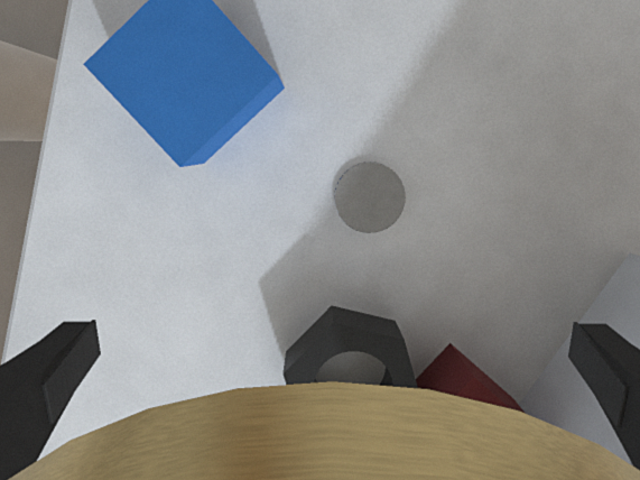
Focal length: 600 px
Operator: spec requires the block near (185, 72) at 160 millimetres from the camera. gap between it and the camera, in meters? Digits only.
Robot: 0.153
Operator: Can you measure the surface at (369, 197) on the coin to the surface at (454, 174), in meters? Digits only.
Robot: 0.029
